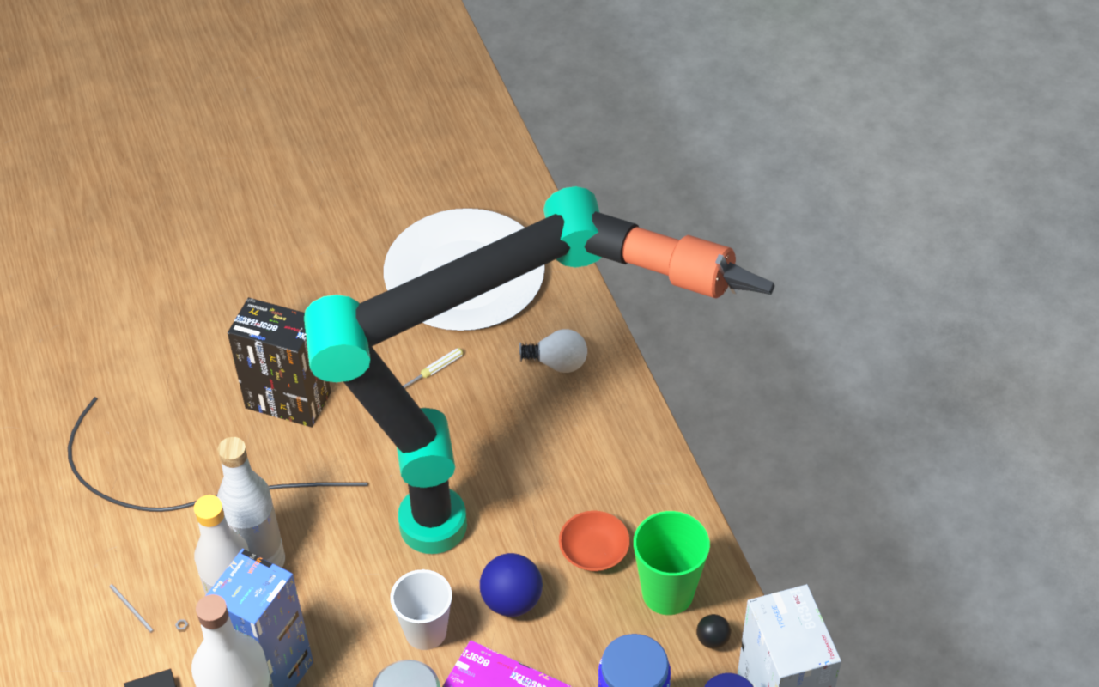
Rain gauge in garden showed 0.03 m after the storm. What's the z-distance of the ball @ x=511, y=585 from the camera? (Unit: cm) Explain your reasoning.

True span ≈ 7.1 cm
Edges: (480, 584), (542, 584)
Span in pixels = 542 − 480 = 62 px
Focal length ≈ 1820 px
Distance = focal length × true span ÷ span in pixels = 1820 × 7.1 ÷ 62 = 208.4 cm
